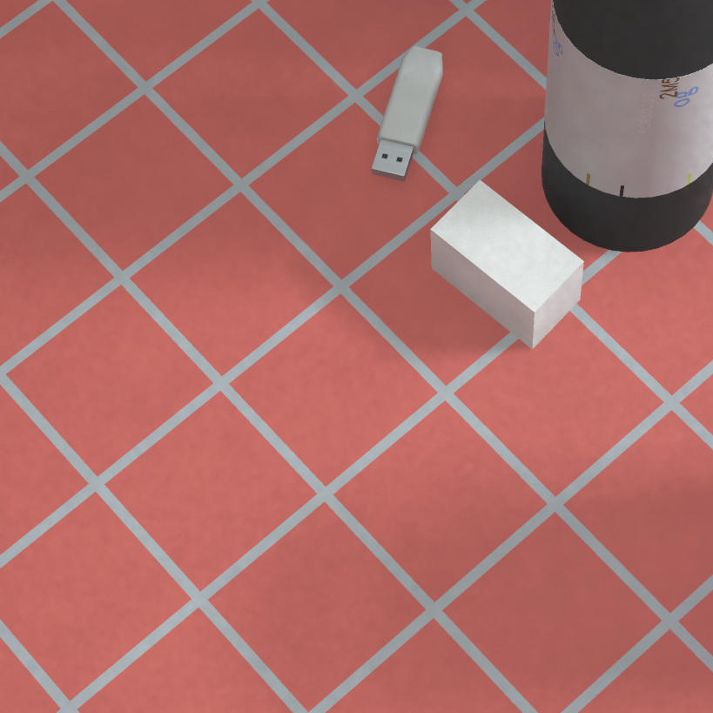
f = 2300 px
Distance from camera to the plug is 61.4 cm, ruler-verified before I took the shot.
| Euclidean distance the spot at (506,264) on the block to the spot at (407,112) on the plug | 6.1 cm. |
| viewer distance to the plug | 61.4 cm. |
